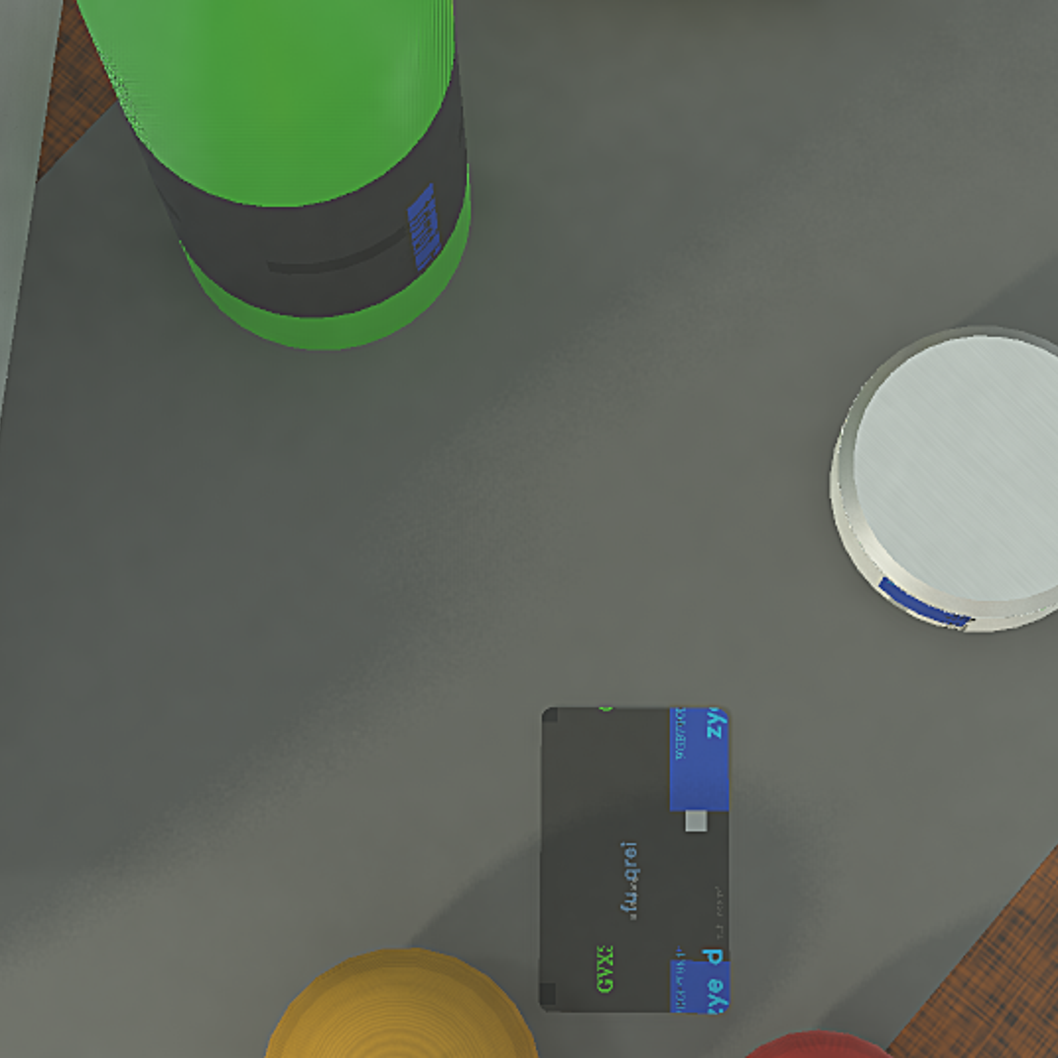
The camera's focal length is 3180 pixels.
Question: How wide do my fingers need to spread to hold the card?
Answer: 54 mm

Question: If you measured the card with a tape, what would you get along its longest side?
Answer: 85 mm

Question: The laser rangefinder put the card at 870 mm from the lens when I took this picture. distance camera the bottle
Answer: 677 mm

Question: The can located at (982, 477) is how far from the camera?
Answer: 864 mm

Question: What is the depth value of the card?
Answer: 870 mm

